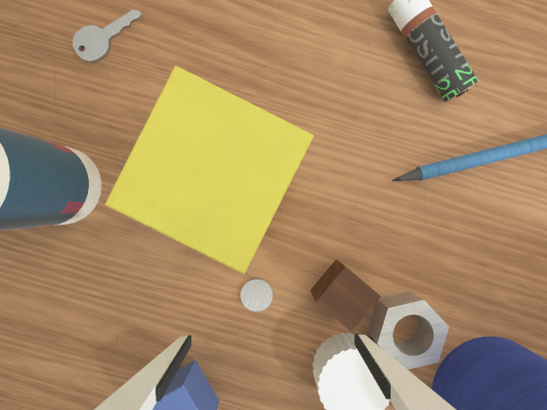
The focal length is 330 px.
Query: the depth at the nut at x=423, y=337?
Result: about 206 mm
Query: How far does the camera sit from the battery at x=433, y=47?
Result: about 197 mm
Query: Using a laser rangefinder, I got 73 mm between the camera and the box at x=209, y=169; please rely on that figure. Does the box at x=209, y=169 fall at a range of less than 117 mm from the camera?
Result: yep
